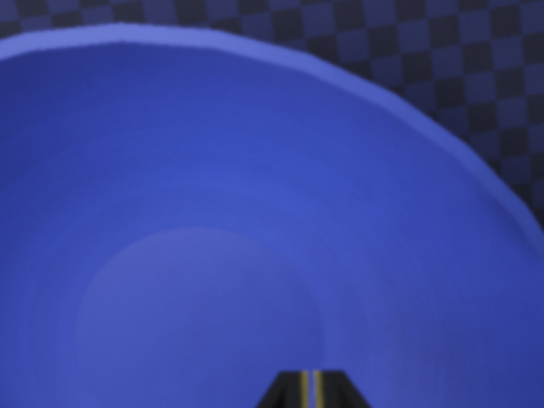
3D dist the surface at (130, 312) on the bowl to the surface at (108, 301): 0.3 inches
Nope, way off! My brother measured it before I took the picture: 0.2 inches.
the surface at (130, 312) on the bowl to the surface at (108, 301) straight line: 0.2 inches
